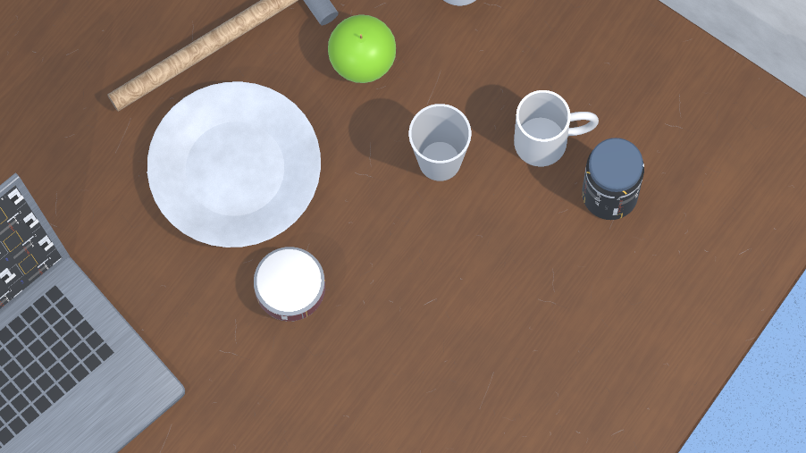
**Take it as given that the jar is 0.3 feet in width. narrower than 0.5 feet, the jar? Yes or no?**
Yes.

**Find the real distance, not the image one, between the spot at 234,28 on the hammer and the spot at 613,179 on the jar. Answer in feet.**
2.3 feet.

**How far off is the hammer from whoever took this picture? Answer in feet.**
15.2 feet.

